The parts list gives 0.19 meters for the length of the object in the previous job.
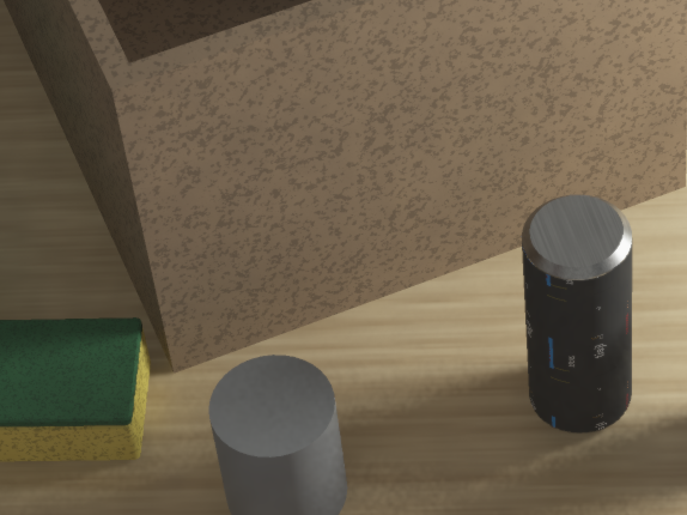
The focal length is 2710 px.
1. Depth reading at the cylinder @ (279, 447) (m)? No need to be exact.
Approximately 1.3 meters.
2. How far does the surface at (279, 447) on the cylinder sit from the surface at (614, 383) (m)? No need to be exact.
It's about 0.2 meters.
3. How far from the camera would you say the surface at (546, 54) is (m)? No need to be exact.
Around 1.4 meters.
